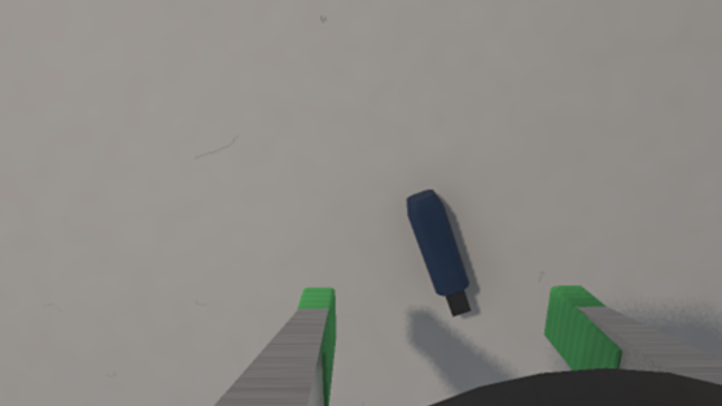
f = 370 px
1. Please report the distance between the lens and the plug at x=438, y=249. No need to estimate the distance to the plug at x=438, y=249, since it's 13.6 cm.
13.6 cm
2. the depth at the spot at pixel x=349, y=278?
15.2 cm
